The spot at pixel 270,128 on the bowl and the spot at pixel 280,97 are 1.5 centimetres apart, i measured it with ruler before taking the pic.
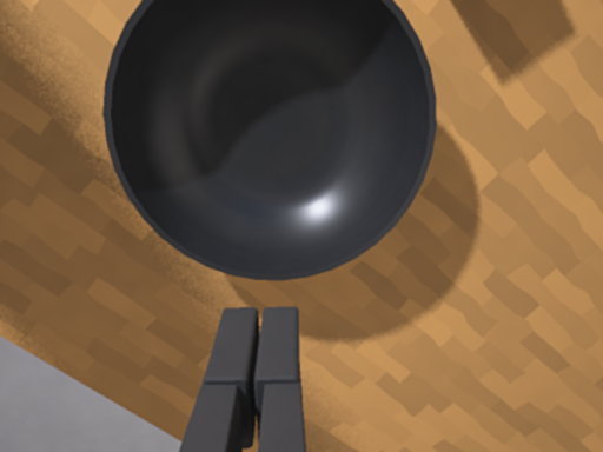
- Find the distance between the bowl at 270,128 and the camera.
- The depth is 19.9 centimetres.
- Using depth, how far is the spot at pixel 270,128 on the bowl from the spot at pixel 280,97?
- According to the information above, 1.5 centimetres.
